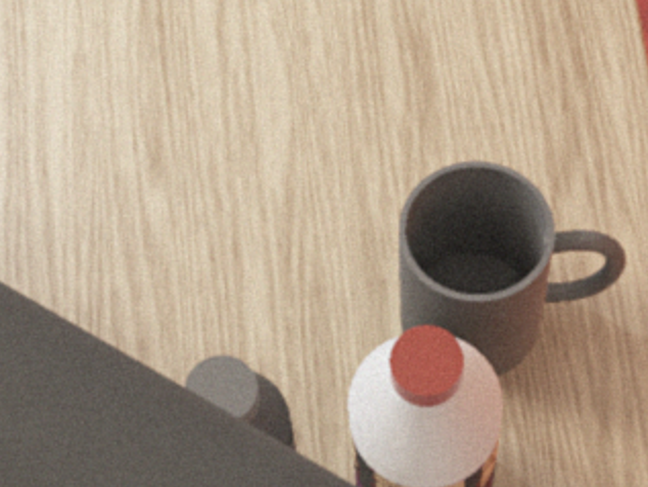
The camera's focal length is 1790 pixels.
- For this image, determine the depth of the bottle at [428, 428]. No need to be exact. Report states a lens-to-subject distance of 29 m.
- I think there's been a mix-up: it looks like 29 inches, not 29 m.
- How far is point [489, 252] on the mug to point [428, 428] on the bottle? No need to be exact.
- Approximately 7 inches
